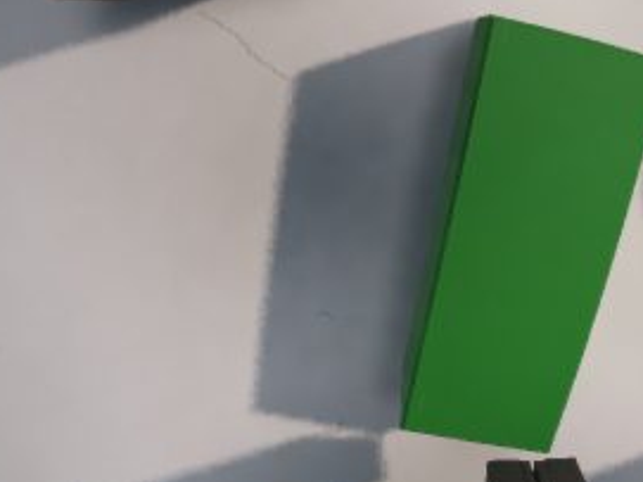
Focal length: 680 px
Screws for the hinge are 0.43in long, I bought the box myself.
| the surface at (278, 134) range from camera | 5in |
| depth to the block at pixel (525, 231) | 4in |
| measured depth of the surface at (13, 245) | 5.6in |
